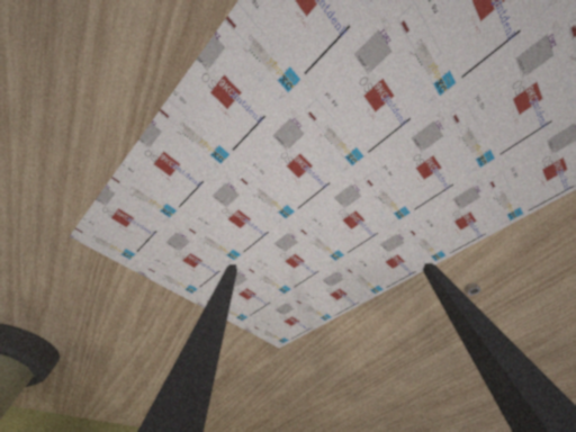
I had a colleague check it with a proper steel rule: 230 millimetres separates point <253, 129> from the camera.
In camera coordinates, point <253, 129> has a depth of 230 millimetres.
